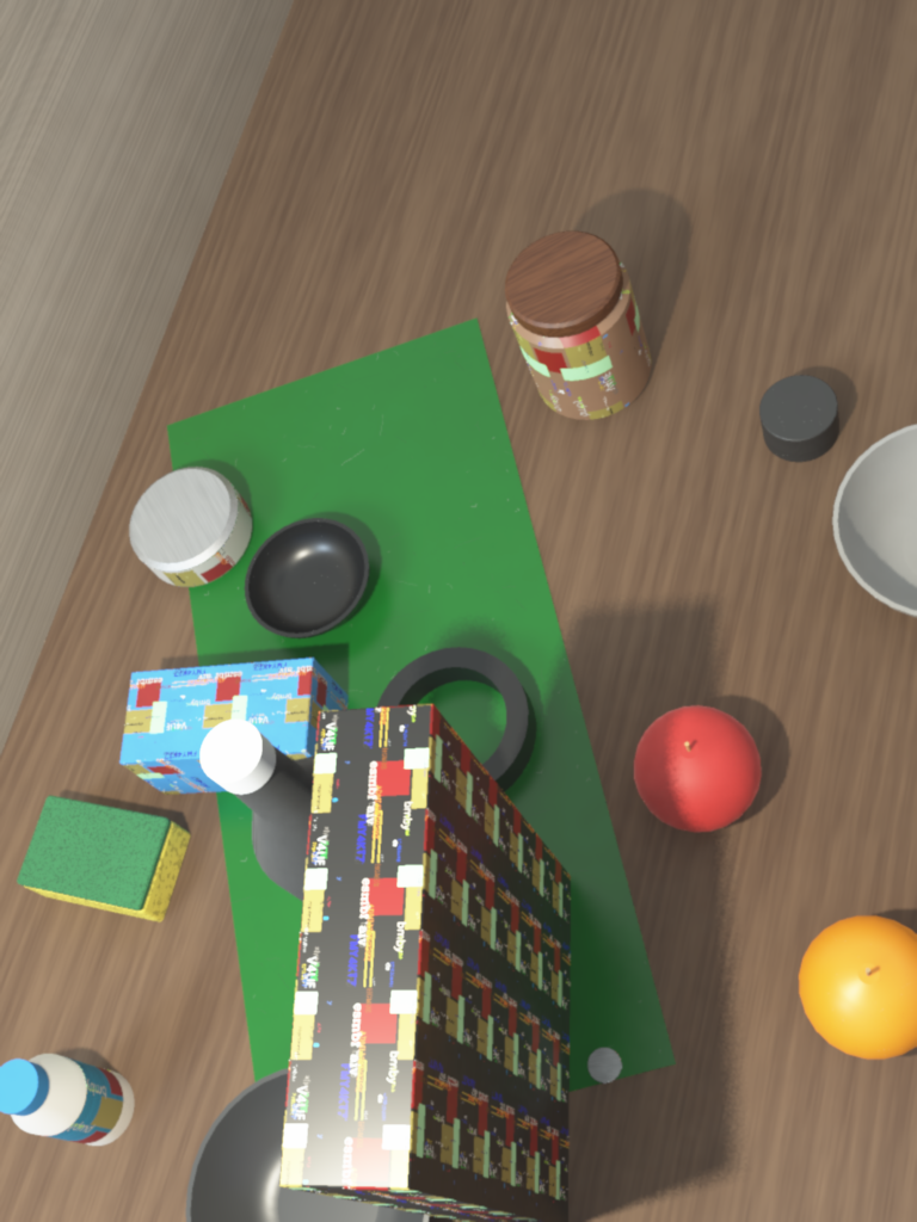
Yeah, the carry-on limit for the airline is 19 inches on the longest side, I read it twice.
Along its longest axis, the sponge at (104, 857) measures 4 inches.
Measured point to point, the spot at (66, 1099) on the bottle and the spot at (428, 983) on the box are 13.9 inches apart.
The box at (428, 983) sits 24.3 inches from the camera.
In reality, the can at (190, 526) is 3.3 inches wide.
